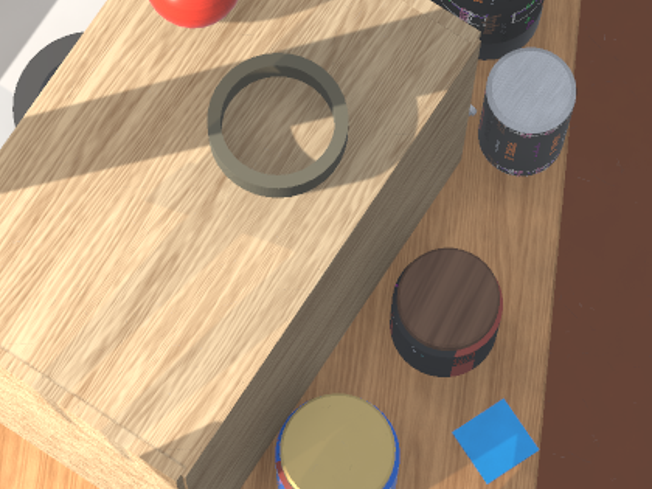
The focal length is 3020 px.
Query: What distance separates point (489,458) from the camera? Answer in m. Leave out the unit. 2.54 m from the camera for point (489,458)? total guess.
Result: 2.25
